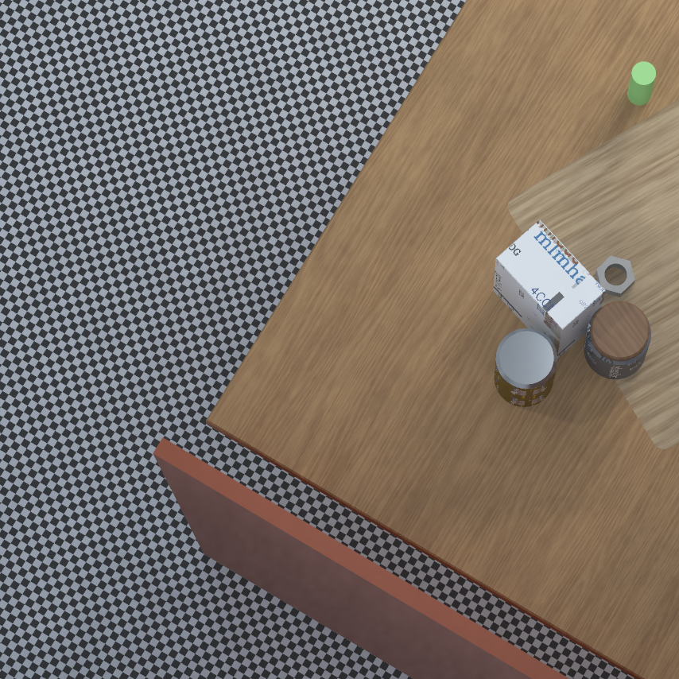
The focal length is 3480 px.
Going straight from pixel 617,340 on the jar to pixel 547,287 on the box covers 0.11m.
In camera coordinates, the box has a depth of 3.69m.
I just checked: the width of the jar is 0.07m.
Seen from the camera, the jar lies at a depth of 3.88m.
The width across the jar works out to 0.07m.
